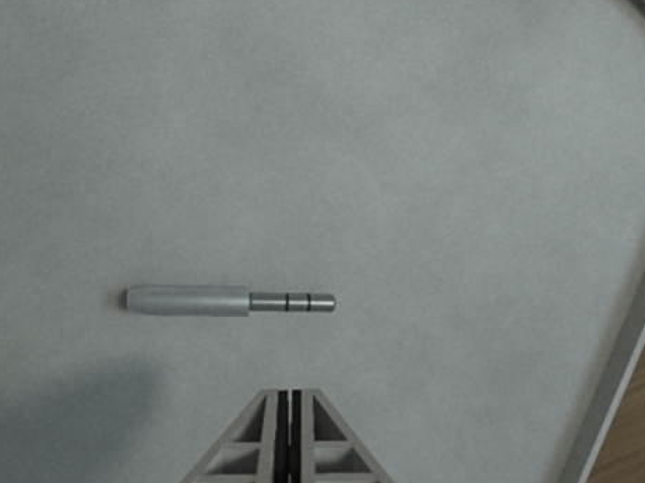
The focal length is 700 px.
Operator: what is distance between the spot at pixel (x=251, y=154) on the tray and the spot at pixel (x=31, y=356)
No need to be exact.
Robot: Estimated: 10 cm.
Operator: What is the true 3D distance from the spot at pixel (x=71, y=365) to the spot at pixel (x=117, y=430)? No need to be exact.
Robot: Somewhere around 3 cm.
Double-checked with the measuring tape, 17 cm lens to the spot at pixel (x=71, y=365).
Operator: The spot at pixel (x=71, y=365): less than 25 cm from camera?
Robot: yes
